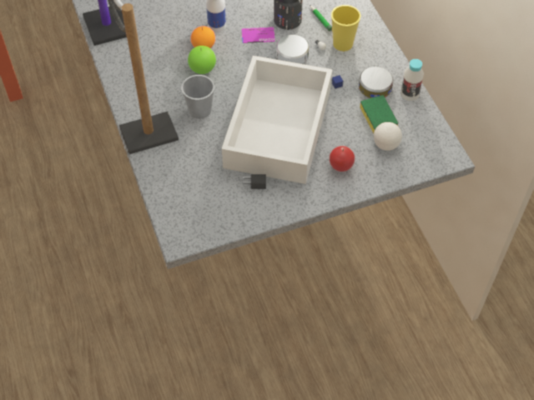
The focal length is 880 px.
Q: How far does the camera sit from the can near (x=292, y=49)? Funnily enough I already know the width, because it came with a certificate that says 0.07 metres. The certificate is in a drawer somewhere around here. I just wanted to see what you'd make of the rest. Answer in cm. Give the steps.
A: True span = 7.0 cm (as stated)
Opposite edges: (276, 47), (308, 50)
Span in the image = sqrt((308 - 276)^2 + (50 - 47)^2) = 32 px
Depth = focal length * true span / span in the image = 880 * 7.0 / 32 = 192.5 cm
